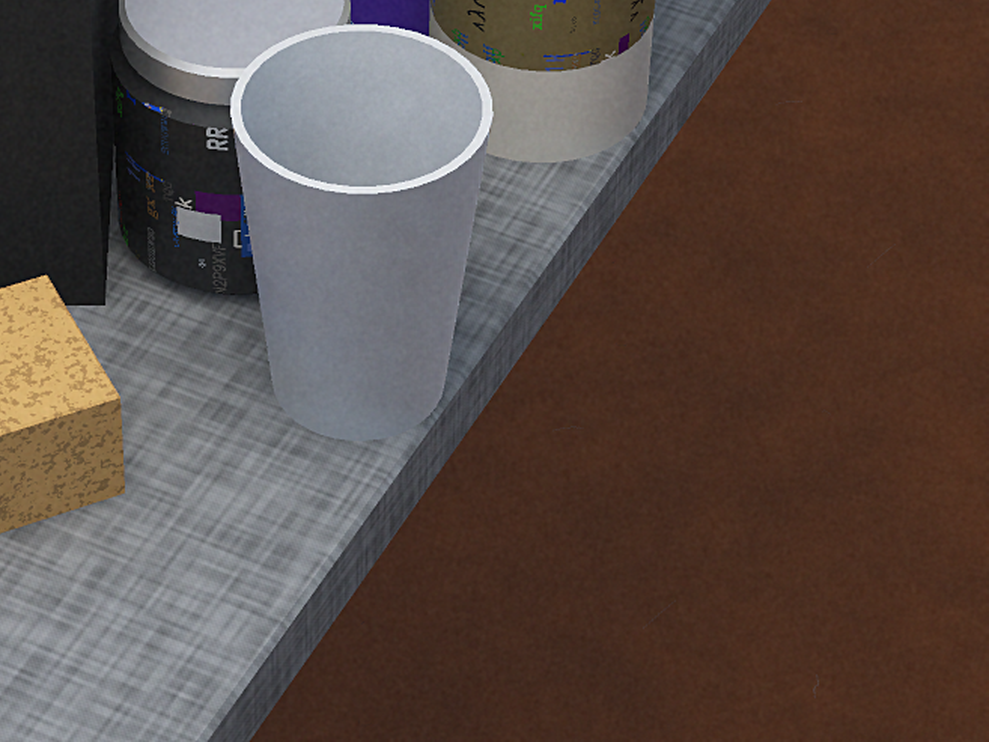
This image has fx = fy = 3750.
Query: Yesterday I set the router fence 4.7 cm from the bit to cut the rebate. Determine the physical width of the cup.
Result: 6.8 cm
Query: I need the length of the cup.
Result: 12.8 cm
